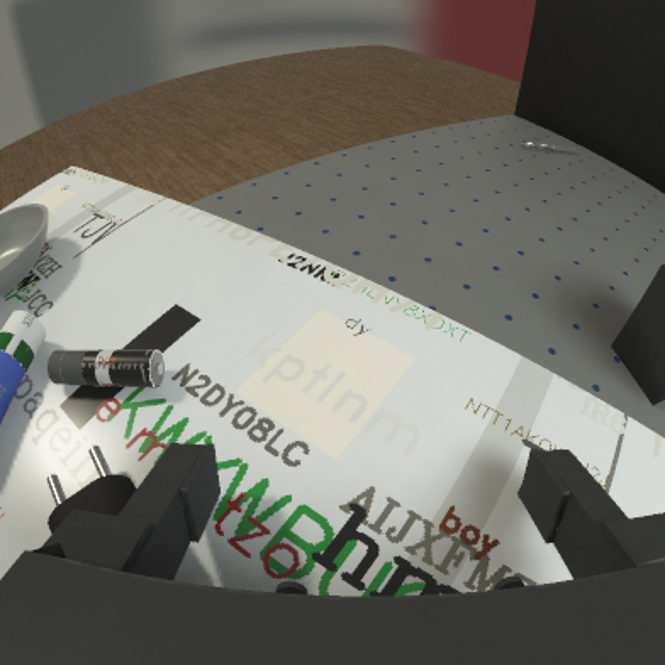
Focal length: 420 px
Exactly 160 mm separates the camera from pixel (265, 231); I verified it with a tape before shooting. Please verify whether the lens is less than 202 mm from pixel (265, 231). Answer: yes
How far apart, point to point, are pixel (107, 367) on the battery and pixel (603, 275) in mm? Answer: approx. 180 mm
